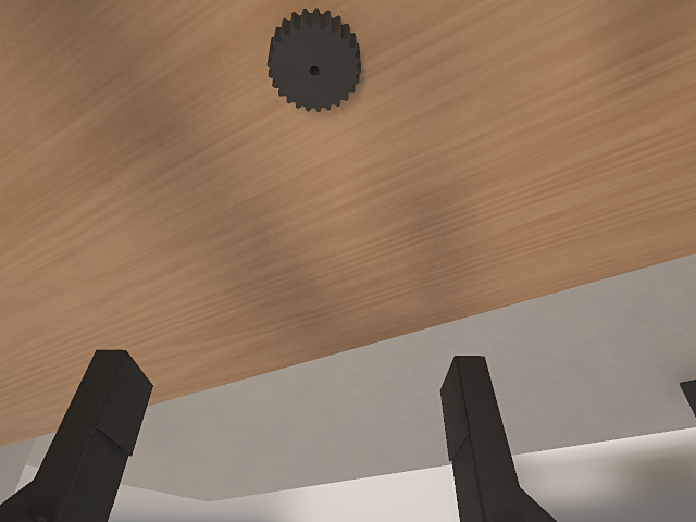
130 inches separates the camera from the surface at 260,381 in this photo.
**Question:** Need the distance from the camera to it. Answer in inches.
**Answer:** 130

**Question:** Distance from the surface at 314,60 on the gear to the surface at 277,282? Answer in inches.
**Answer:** 11.2

